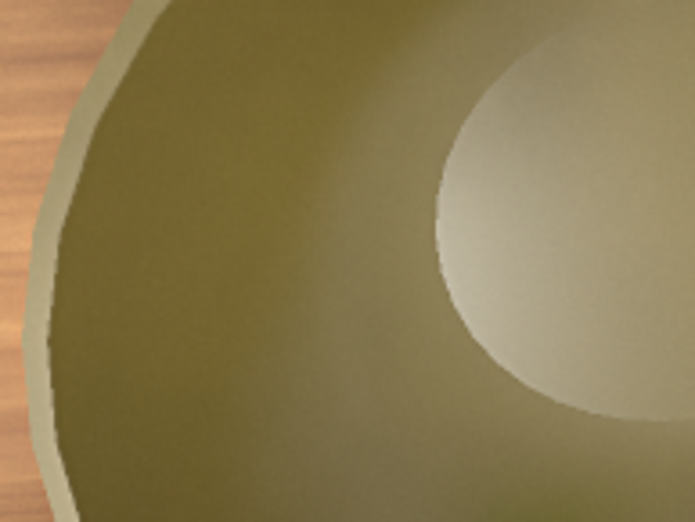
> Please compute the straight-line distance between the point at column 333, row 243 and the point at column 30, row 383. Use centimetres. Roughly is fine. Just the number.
6
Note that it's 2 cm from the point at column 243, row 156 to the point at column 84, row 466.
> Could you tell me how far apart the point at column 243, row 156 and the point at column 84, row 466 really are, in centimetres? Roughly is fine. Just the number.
2
